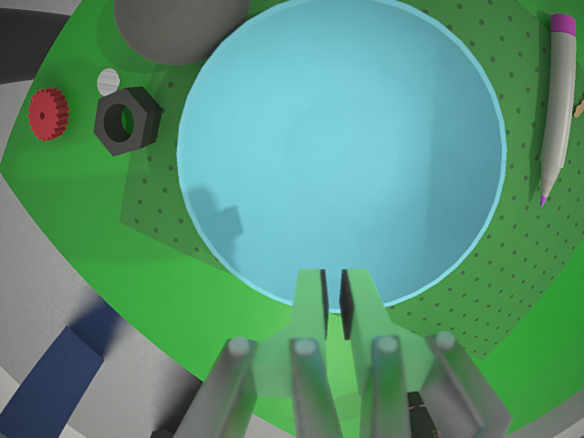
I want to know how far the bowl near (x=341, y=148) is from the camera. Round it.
roughly 7 in
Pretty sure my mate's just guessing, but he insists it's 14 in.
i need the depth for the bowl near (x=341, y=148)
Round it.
roughly 7 in
